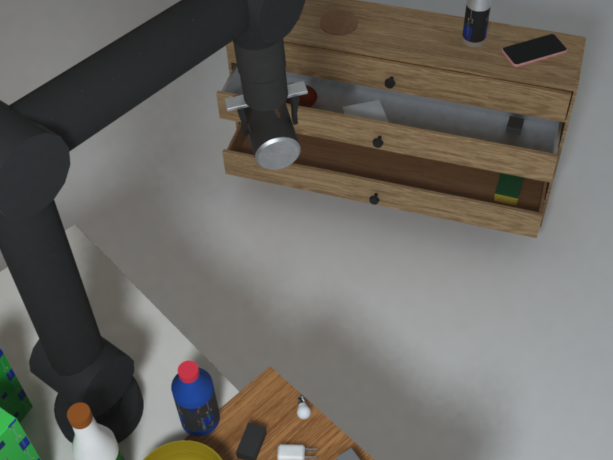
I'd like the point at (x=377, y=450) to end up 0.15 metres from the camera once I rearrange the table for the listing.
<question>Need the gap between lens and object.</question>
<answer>2.16 metres</answer>
